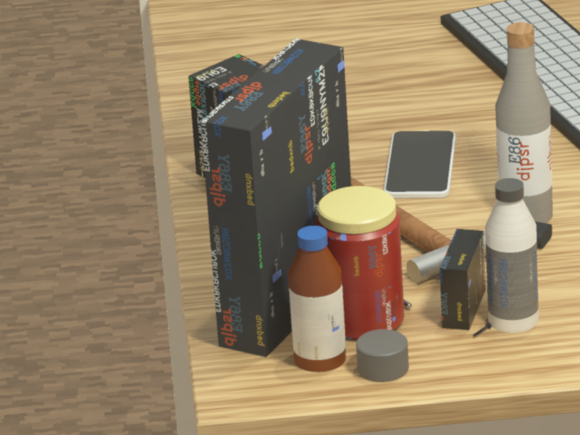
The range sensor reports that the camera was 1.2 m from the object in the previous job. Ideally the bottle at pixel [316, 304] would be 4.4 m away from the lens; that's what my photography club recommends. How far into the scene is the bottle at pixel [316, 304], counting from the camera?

Looks like 3.61 m.

